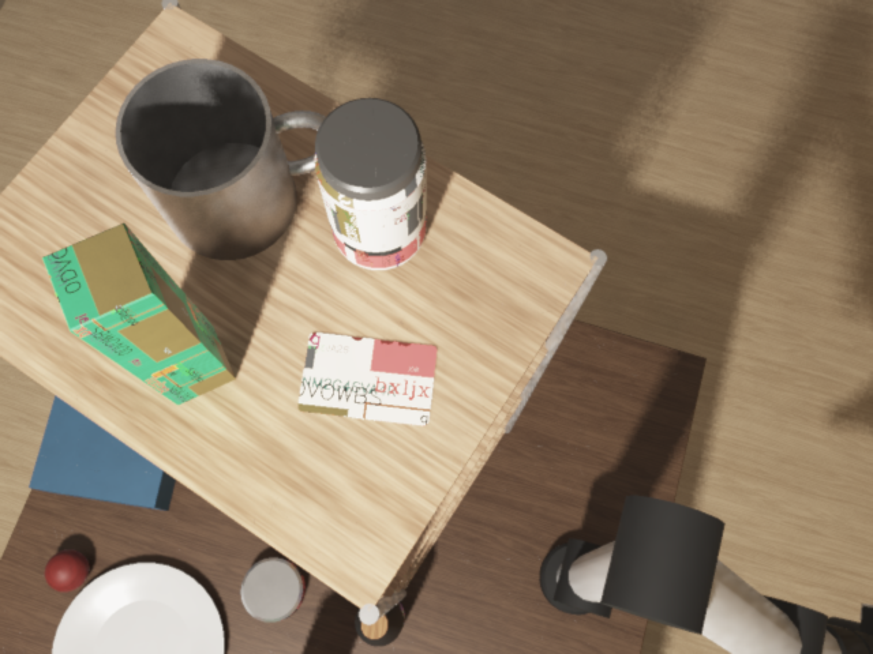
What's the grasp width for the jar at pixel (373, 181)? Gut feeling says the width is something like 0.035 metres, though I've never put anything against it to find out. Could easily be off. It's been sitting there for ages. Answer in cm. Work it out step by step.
Depth: about 48.4 cm
Opposite edges: (319, 183), (424, 183)
Size in pixels = 424 - 319 = 105 px
Focal length: about 840 px
True size = depth * size in pixels / focal length = 48.4 * 105 / 840 = 6.0 cm
